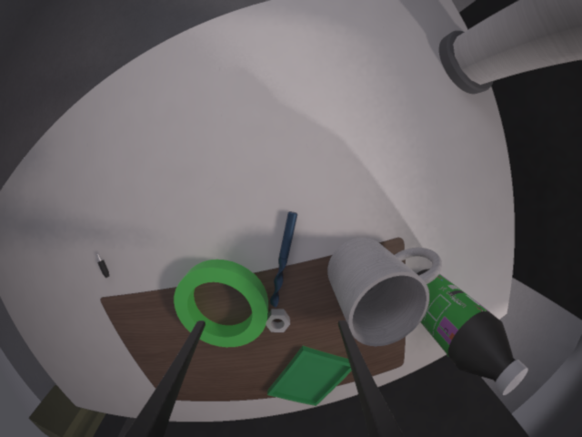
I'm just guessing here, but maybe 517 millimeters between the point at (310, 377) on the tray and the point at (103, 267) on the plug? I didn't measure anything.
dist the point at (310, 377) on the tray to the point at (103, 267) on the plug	331 millimeters.
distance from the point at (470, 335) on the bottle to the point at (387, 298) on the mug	102 millimeters.
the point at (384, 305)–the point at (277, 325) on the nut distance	128 millimeters.
